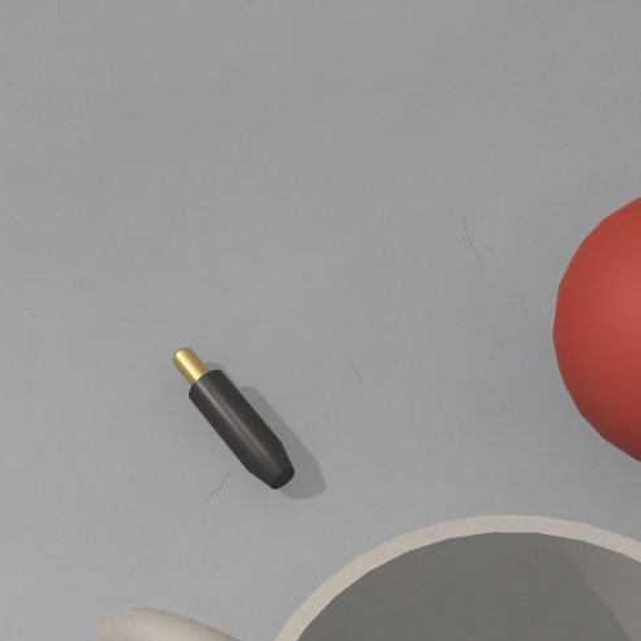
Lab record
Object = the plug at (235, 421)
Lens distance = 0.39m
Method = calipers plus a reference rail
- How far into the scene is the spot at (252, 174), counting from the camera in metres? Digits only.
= 0.45
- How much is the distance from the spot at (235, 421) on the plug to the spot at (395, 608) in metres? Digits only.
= 0.104
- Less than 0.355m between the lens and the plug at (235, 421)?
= No
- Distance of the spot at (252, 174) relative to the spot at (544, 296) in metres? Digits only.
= 0.092
